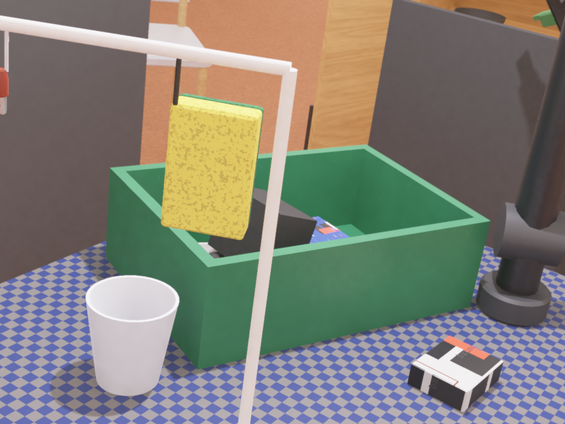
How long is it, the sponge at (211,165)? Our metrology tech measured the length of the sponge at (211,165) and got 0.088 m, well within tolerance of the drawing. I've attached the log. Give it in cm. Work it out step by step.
True size = 8.8 cm (as stated)
There's nothing to calculate: the length is 8.8 cm.
